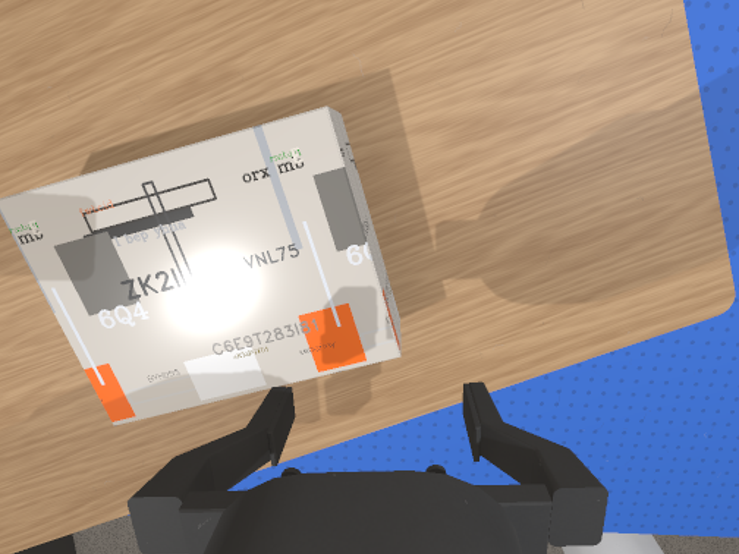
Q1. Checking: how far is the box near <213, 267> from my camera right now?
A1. That's 6.7 inches.

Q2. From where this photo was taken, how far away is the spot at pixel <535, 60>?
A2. The depth is 6.6 inches.

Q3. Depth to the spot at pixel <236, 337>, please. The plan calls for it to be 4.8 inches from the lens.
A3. 7.1 inches.

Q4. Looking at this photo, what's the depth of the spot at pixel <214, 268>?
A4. It's roughly 6.7 inches from the lens.

